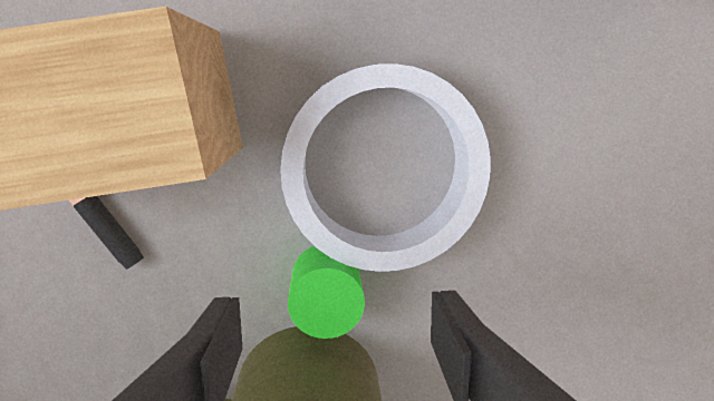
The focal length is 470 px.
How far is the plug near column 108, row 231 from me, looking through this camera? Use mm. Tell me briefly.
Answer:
Approximately 226 millimeters.
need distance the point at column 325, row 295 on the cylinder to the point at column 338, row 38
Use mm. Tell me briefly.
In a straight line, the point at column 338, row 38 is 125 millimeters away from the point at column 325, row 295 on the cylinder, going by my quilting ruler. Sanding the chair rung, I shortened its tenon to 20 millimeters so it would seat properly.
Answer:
The stated value is 125 millimeters.
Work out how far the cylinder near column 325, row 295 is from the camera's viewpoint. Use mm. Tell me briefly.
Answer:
It's 225 millimeters away.
